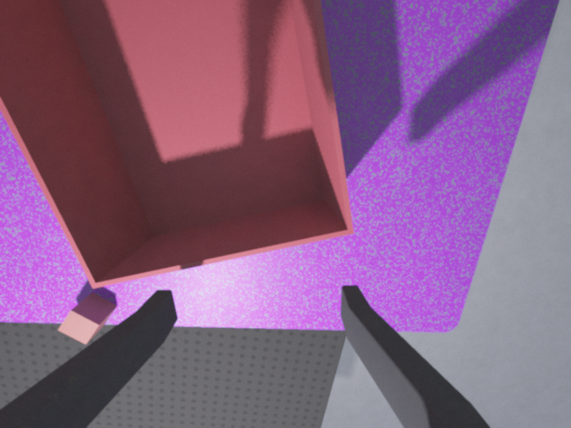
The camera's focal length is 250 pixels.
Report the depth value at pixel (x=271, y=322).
28.3 cm

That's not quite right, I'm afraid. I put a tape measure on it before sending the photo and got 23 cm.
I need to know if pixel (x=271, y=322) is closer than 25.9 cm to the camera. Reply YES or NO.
YES

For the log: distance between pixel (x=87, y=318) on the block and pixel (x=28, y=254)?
7.4 cm

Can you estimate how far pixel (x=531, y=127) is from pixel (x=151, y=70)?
127.7 cm

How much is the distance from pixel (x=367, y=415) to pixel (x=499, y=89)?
168.2 cm

